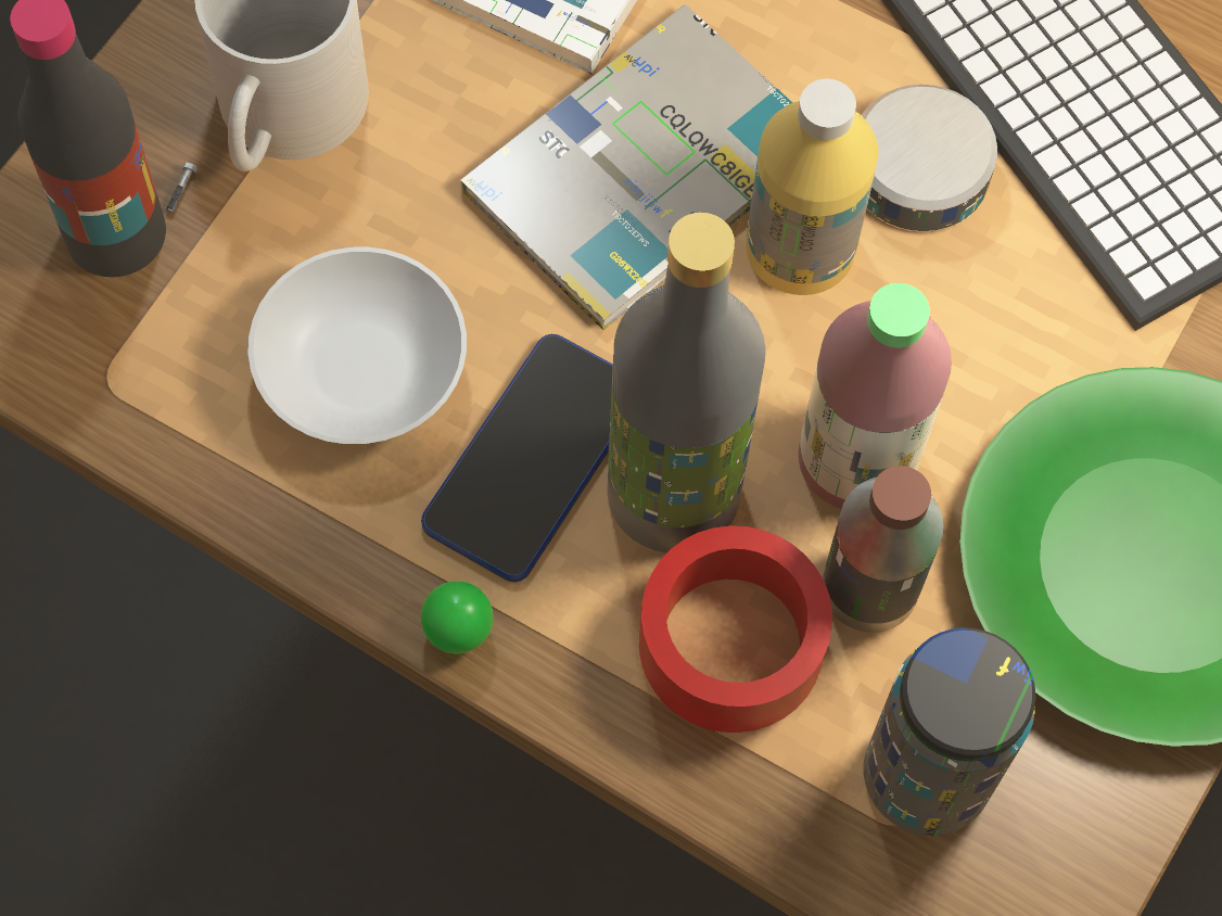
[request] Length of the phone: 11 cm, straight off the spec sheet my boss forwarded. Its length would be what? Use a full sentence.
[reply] The longest visible dimension of the phone is 11 cm.
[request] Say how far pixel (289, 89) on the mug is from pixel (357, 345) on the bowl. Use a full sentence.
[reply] Measured in 3D, the distance from pixel (289, 89) on the mug to pixel (357, 345) on the bowl is 12 cm.
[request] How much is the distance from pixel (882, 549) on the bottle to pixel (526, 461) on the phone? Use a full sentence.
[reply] A straight line from pixel (882, 549) on the bottle to pixel (526, 461) on the phone would be 18 cm long.
